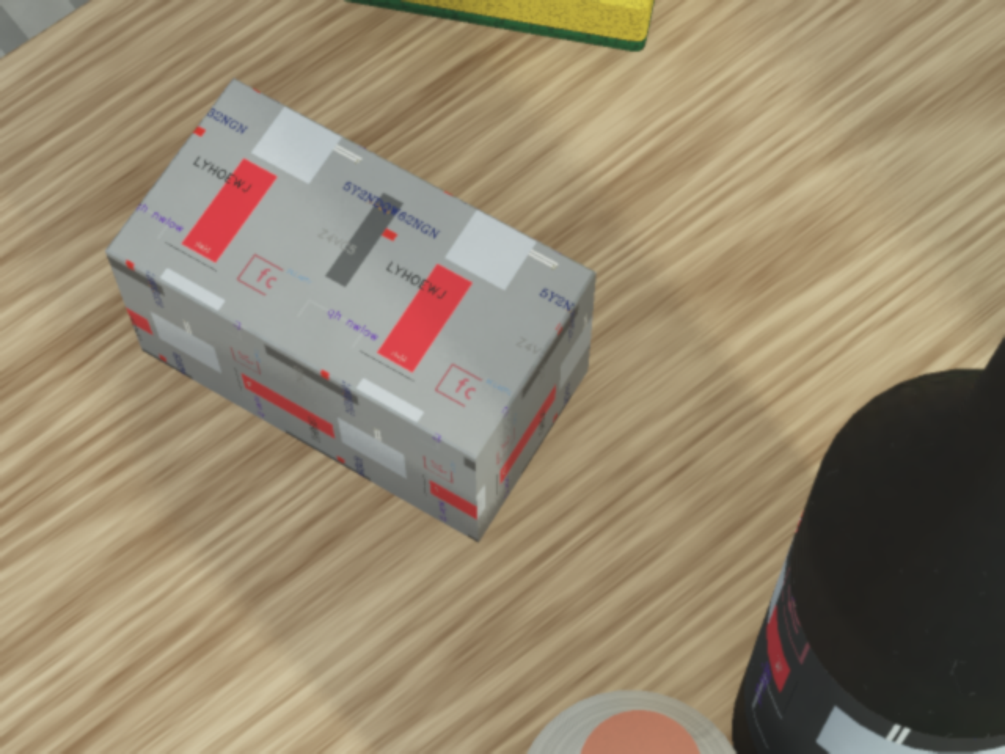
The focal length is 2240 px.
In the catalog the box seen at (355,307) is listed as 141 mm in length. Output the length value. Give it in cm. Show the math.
Real span = 14.1 cm (given)
So the length is 14.1 cm.
